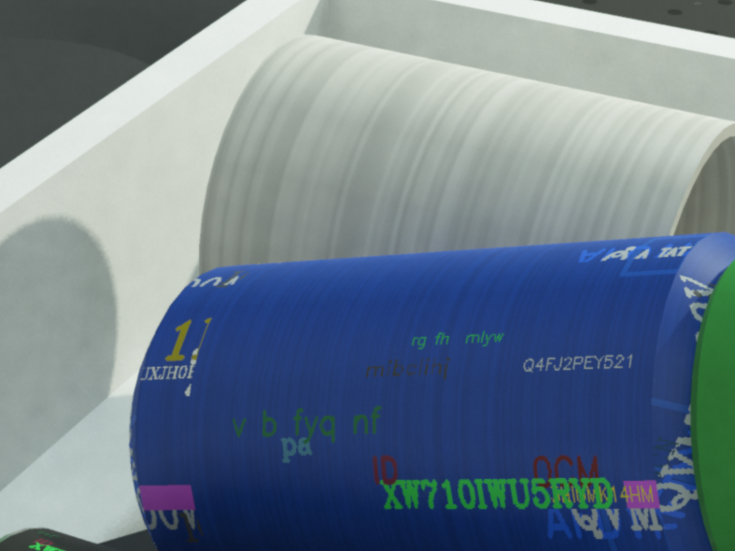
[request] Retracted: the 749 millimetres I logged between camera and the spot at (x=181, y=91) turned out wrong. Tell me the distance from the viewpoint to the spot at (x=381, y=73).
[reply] Approx. 539 millimetres
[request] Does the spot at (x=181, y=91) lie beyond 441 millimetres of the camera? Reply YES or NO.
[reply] YES
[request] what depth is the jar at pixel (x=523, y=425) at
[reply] Approx. 405 millimetres
